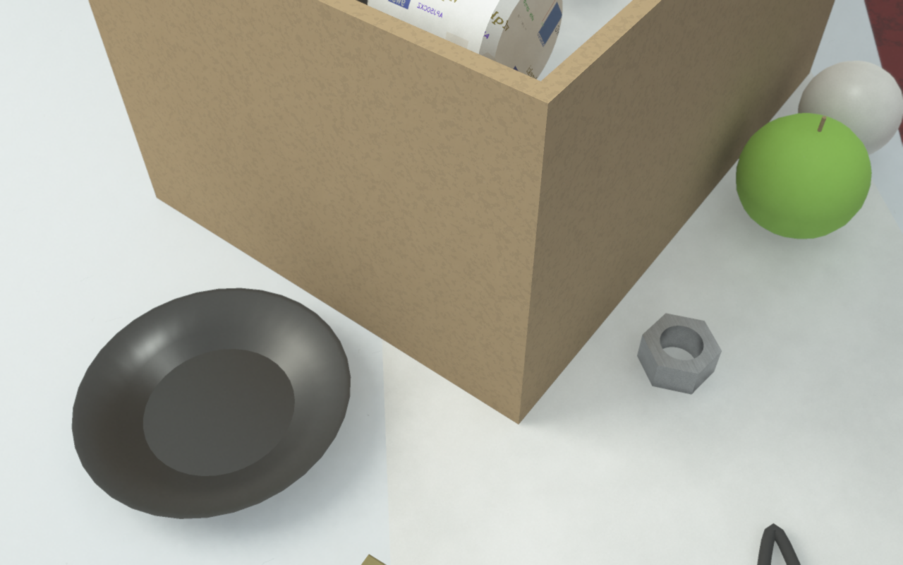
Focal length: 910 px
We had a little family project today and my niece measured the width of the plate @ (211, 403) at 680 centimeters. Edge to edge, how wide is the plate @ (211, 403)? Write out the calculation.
680 centimeters can't be right, so I'll go by the picture.
Distance ≈ 48.9 cm
Edge pixels: (79, 457), (343, 349)
Apparent size = √((343 - 79)² + (457 - 349)²) = 285 px
Real size = distance × apparent size / focal length = 48.9 × 285 / 910 = 15.3 cm
